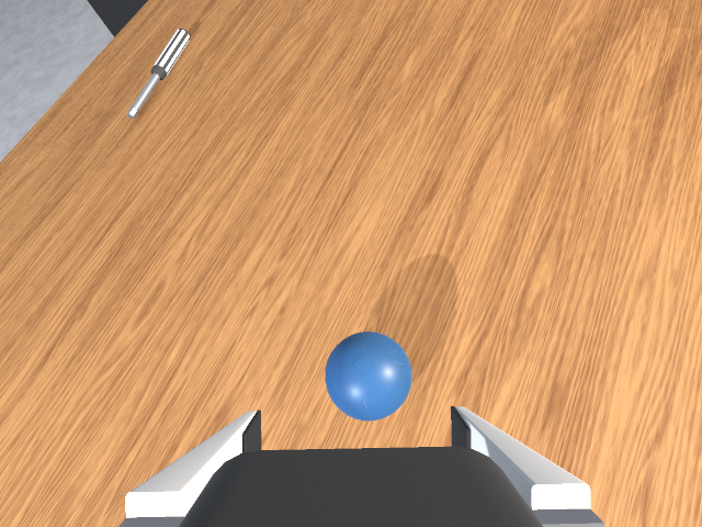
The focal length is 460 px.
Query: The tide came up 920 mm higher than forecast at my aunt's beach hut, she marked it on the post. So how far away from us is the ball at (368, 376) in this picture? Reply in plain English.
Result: Roughly 277 mm.
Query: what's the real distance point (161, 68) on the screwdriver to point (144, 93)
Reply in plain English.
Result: About 41 mm, straight-line.
